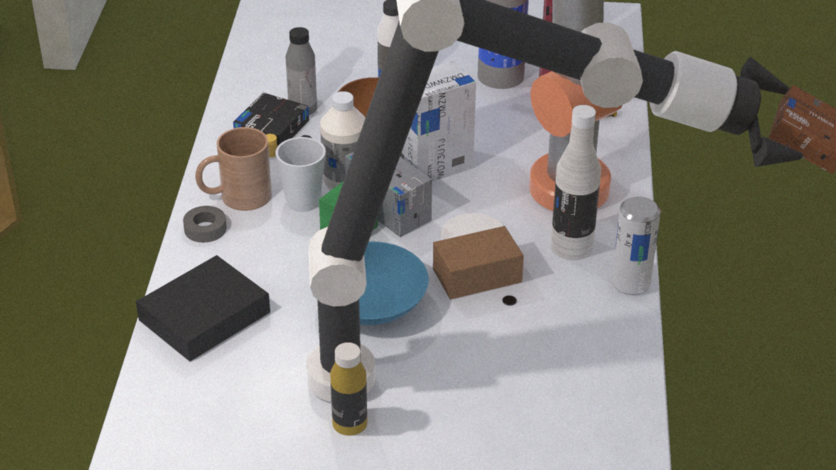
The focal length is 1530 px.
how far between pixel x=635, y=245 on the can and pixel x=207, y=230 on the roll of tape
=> 0.6 meters
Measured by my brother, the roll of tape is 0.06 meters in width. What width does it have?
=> 0.06 meters
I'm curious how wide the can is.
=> 0.05 meters
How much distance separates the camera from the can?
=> 2.04 meters
